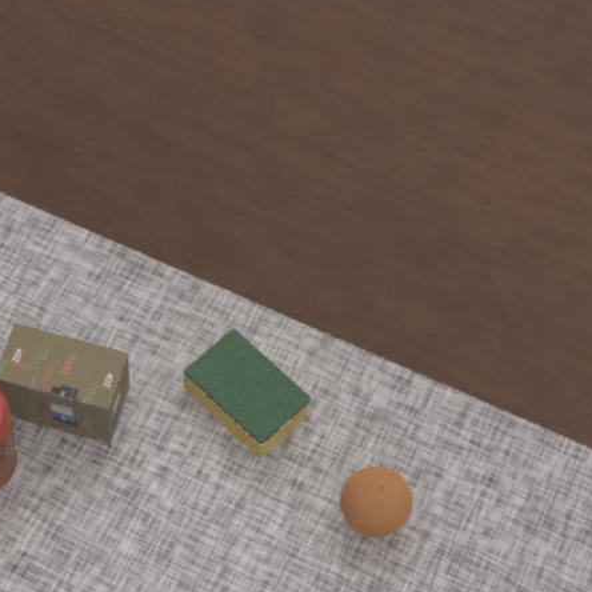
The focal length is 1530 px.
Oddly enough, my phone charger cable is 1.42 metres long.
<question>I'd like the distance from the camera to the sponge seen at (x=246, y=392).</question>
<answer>1.5 metres</answer>
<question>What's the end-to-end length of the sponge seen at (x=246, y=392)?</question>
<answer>0.12 metres</answer>
